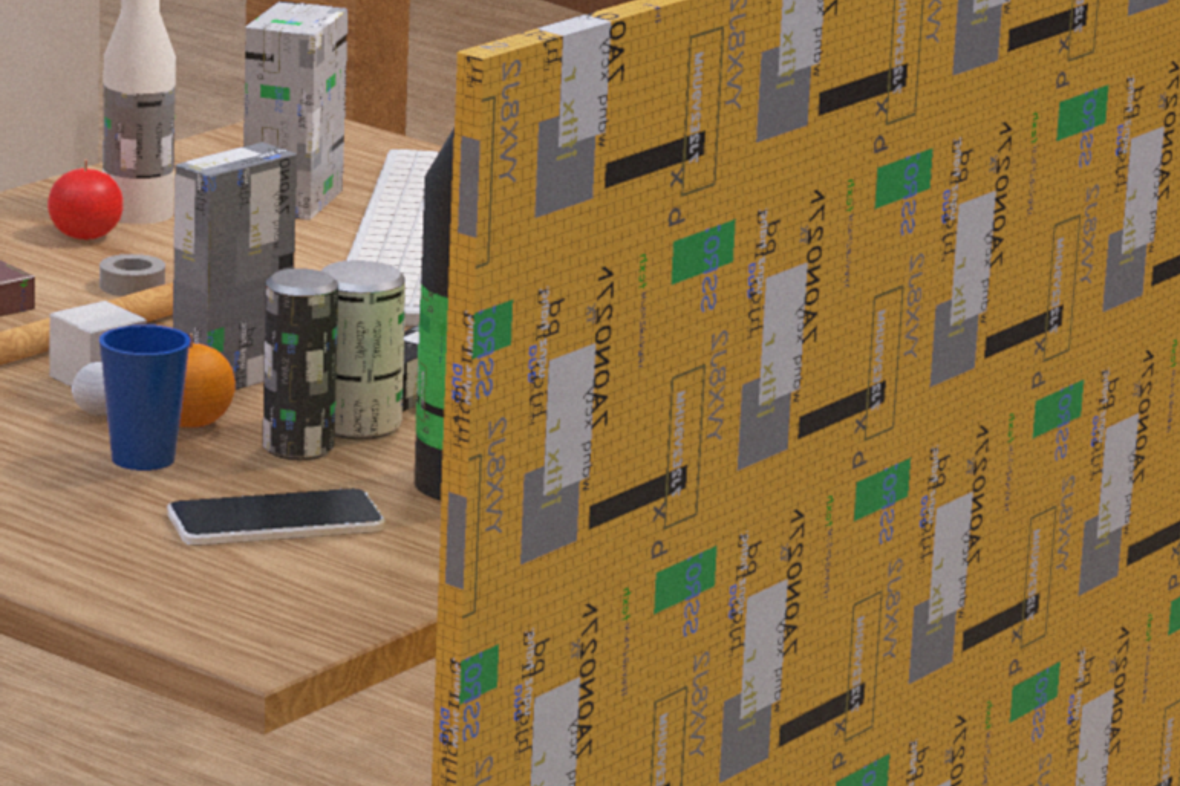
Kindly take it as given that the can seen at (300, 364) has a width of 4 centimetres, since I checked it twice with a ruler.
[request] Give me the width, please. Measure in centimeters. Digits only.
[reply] 4
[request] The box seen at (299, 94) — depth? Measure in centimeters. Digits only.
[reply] 299
